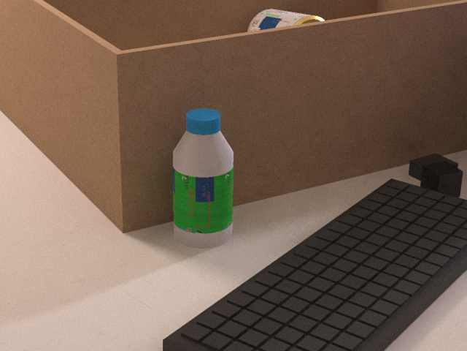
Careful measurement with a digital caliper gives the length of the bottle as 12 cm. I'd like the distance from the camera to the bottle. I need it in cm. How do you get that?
Physical size ≈ 12.0 cm (from the question)
Edge pixels: (203, 109), (203, 248)
Size in pixels = 248 - 109 = 139 px
Focal length ≈ 960 px
Distance from the camera = focal length × physical size / size in pixels = 960 × 12.0 / 139 = 82.9 cm
